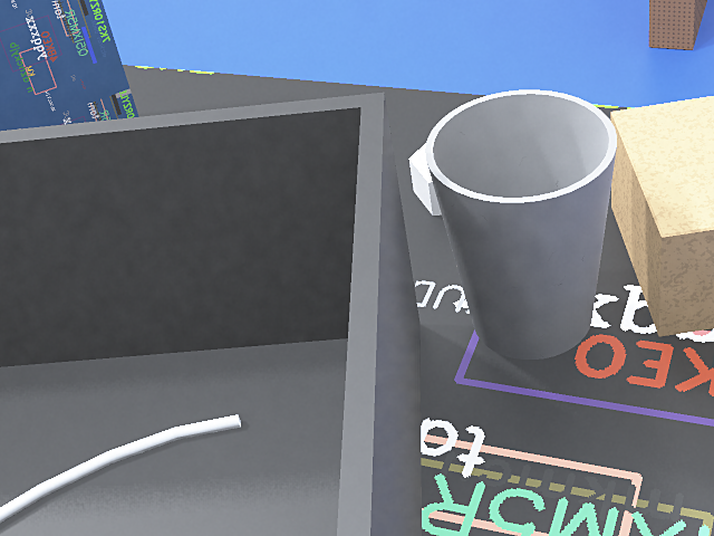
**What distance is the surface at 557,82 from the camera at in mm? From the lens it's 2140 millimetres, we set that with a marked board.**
The depth is 2140 mm.

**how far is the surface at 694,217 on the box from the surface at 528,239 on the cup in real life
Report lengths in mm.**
72 mm

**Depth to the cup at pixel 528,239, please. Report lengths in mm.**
The depth is 442 mm.

